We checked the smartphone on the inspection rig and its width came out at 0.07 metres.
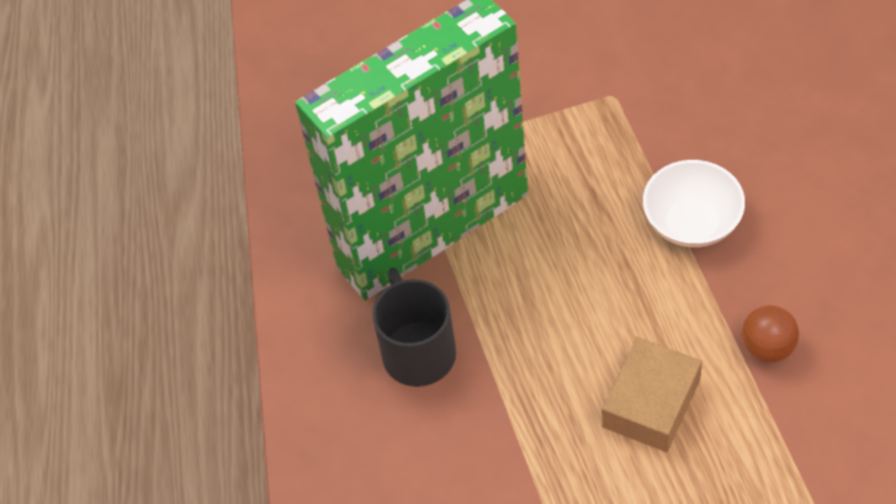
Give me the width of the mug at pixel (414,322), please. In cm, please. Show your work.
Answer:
Depth ≈ 168.7 cm
Edges: (376, 333), (450, 318)
Apparent span = √((450 − 376)² + (333 − 318)²) = 76 px
Focal length ≈ 1670 px
Real span = depth × apparent span / focal length = 168.7 × 76 / 1670 = 7.7 cm
